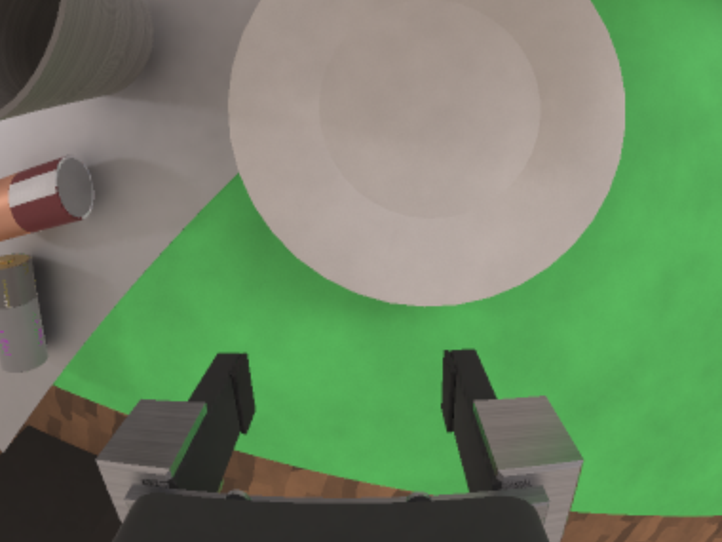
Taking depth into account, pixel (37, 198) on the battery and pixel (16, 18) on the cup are 8.6 centimetres apart.
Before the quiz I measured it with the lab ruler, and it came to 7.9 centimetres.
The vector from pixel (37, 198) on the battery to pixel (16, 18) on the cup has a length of 7.9 centimetres.
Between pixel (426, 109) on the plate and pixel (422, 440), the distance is 16.2 centimetres.
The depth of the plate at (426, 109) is 18.8 centimetres.
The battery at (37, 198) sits 17.7 centimetres from the camera.
